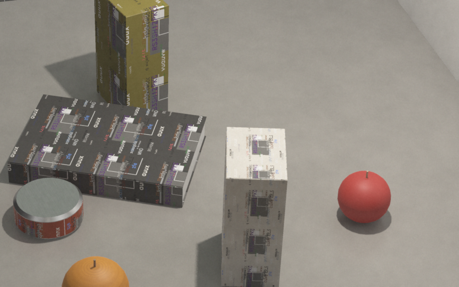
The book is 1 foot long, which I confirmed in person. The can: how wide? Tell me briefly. 0.4 feet wide.
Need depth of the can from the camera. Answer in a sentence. It's 6.8 feet away.
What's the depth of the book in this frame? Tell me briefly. Depth: 7.2 feet.
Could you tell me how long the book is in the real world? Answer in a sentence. I'll go with the given 1 foot.
